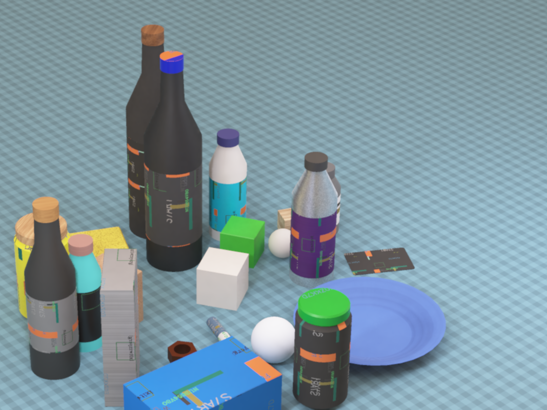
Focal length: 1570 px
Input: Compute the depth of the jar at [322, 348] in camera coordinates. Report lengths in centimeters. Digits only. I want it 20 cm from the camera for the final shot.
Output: 180
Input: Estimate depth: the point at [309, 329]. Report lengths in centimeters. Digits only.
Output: 179
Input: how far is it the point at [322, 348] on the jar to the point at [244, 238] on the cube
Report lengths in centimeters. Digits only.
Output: 32
